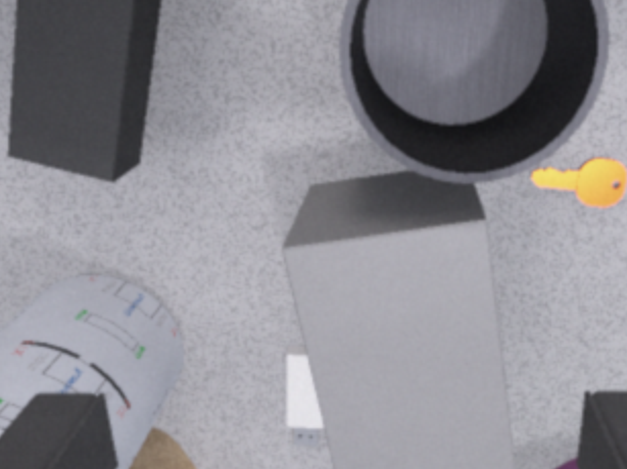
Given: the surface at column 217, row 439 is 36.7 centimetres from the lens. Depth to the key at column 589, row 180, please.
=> The key at column 589, row 180 has a depth from the camera of 28.4 centimetres.
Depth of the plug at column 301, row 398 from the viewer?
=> The depth of the plug at column 301, row 398 is 34 centimetres.
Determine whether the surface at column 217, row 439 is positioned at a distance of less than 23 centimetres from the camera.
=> no
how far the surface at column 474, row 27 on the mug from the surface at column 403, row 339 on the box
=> The surface at column 474, row 27 on the mug and the surface at column 403, row 339 on the box are 13.2 centimetres apart.
